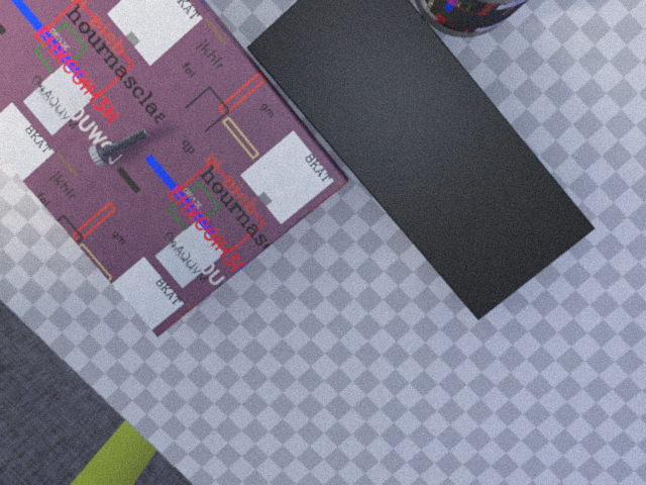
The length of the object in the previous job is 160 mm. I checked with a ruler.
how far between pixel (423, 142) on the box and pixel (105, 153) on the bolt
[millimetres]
About 165 mm

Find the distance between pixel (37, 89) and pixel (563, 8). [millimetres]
About 286 mm

